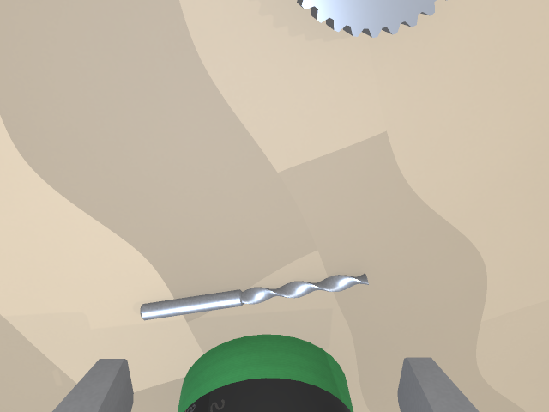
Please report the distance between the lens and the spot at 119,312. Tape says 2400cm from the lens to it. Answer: Roughly 11.8cm. The 2400cm figure must have the wrong number or unit.
